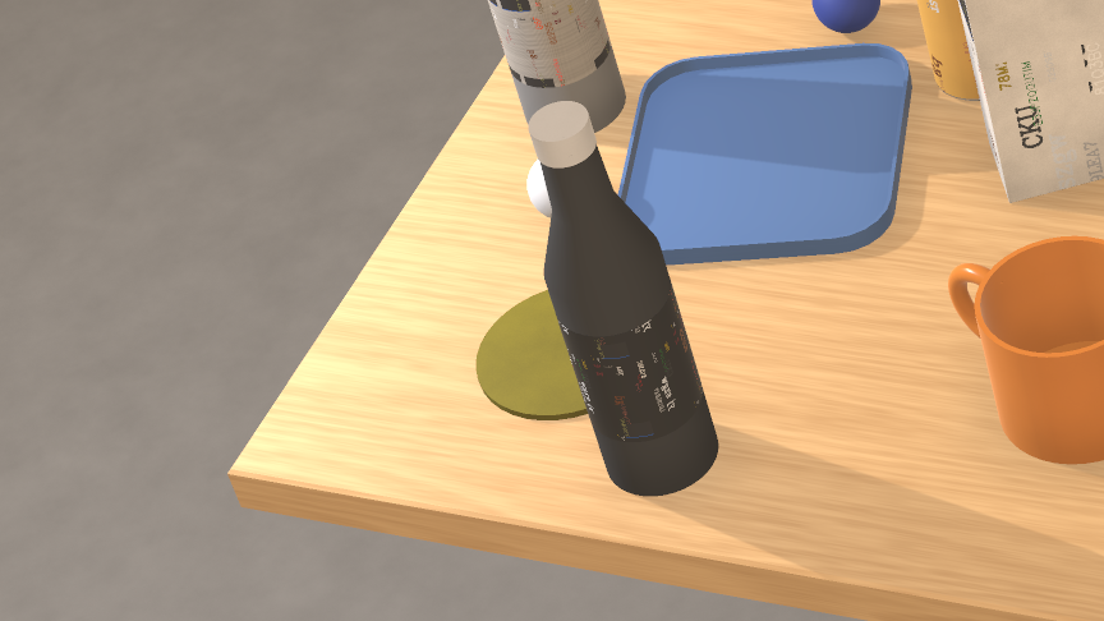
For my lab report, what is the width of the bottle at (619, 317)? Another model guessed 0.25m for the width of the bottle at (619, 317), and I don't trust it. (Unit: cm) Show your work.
Distance ≈ 191.1 cm
Opposite edges: (556, 316), (670, 279)
Size in pixels = √((670 - 556)² + (316 - 279)²) = 120 px
Focal length ≈ 3850 px
Real size = distance · size in pixels / focal length = 191.1 · 120 / 3850 = 6.0 cm
